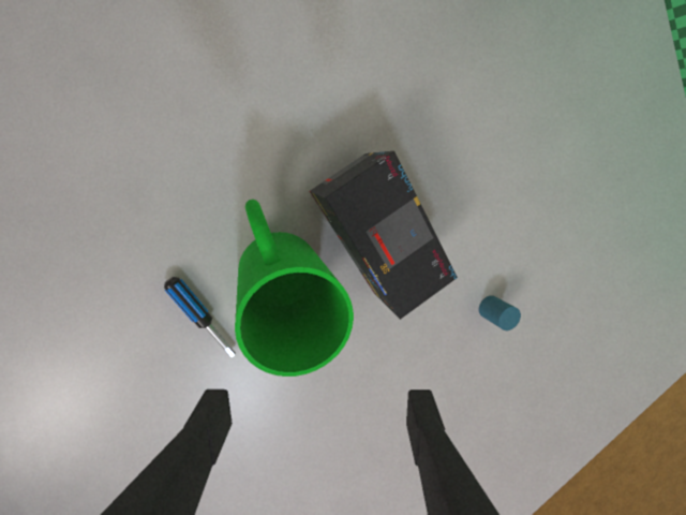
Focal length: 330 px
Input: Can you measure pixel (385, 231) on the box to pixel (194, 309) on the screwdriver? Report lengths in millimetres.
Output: 165 millimetres.
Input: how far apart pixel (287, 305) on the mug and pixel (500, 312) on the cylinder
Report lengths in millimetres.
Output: 214 millimetres.
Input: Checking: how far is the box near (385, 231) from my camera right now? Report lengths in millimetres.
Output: 246 millimetres.
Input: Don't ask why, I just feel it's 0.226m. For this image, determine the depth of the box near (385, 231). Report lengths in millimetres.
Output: 246 millimetres.
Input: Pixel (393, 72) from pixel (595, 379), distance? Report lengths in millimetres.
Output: 478 millimetres.
